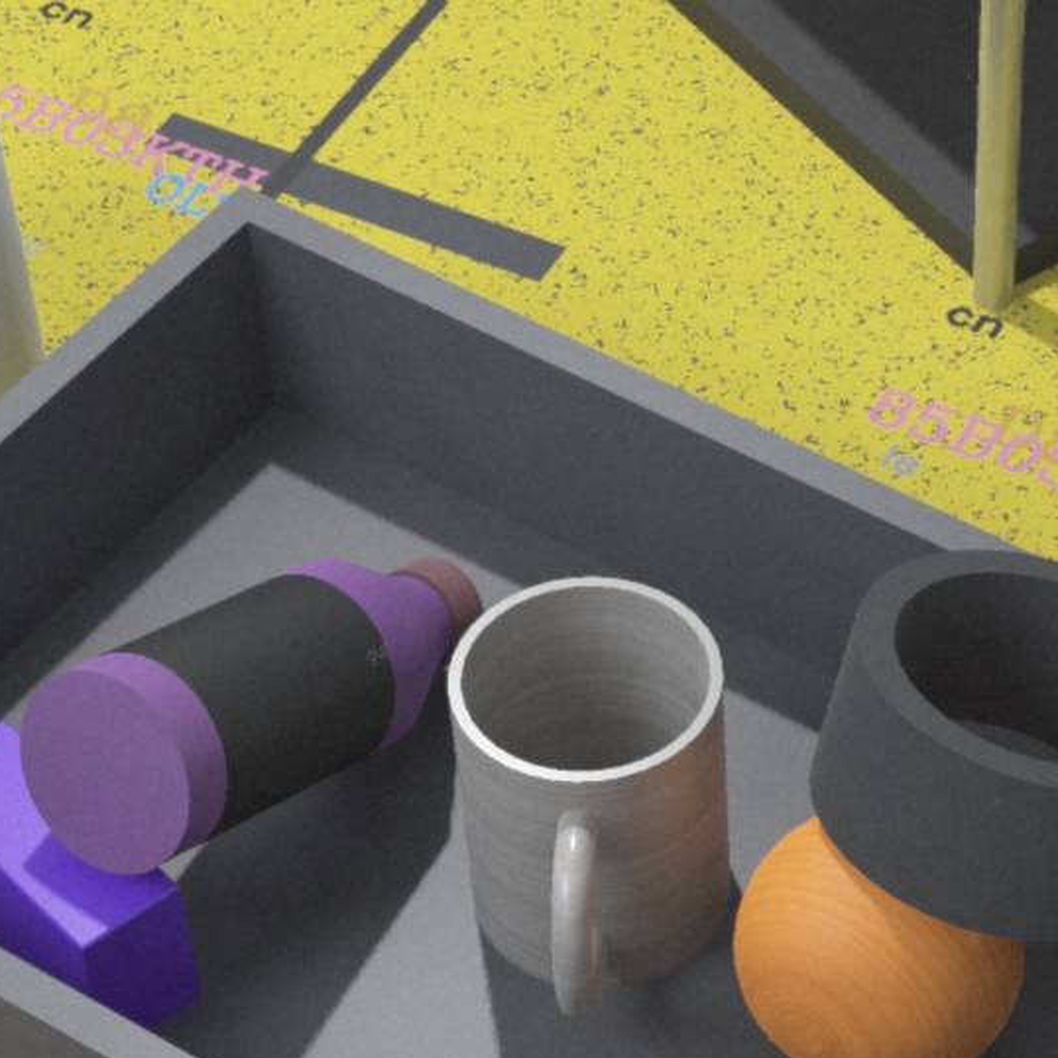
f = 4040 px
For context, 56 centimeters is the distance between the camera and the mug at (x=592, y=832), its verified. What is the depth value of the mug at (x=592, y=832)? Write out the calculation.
Depth ≈ 56.0 cm (given)
No estimate is needed, so the answer is 56.0 cm.
